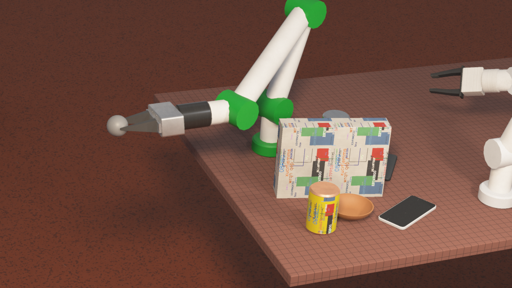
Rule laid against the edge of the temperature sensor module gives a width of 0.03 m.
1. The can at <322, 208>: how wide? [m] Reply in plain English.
I'd put it at 0.07 m.
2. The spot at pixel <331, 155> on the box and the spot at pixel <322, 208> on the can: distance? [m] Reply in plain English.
0.19 m or so.
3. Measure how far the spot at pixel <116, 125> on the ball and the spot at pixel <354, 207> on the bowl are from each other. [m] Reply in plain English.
I'd say 0.64 m.
